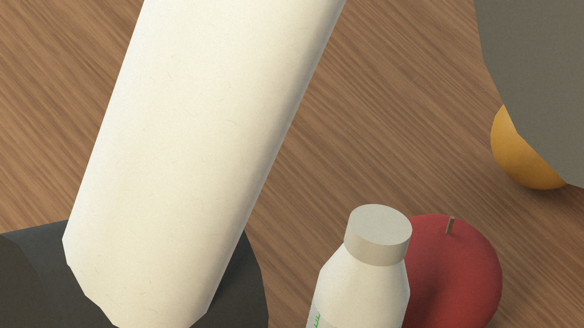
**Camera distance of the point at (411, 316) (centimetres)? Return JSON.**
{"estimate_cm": 105}

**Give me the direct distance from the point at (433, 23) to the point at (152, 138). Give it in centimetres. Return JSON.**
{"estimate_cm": 57.1}

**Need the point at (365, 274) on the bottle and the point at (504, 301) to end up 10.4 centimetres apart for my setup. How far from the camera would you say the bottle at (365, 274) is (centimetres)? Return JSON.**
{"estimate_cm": 95.9}

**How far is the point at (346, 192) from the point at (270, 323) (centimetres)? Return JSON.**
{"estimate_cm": 12.9}

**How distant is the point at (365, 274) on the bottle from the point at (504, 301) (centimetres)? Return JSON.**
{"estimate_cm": 19}

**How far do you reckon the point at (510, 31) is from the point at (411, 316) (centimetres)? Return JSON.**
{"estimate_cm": 56.3}

